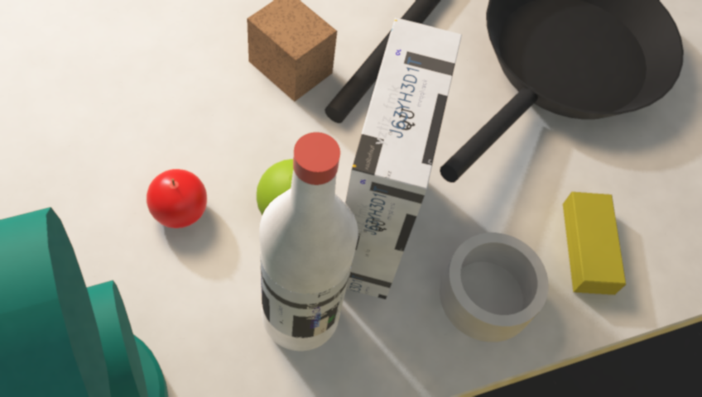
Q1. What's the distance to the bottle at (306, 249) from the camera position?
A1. 0.545m or so.

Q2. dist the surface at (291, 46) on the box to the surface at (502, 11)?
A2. About 0.292m.

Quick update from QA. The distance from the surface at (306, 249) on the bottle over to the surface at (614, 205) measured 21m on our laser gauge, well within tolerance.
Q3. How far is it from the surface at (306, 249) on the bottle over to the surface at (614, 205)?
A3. I think there's been a mix-up: it looks like 0.438m, not 21m.

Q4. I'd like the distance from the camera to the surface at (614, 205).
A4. Somewhere near 0.836m.

